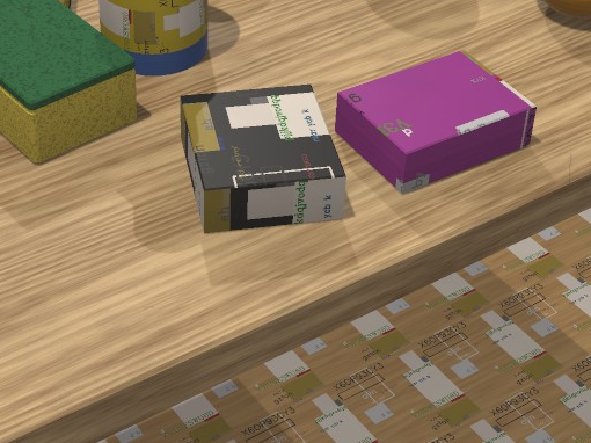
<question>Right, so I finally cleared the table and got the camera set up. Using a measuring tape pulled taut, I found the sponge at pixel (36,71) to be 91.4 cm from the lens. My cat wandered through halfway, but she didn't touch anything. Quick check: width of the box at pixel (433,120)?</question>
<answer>around 11.7 cm</answer>
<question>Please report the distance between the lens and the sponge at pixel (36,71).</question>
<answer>91.4 cm</answer>
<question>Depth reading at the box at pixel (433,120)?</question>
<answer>around 90.4 cm</answer>
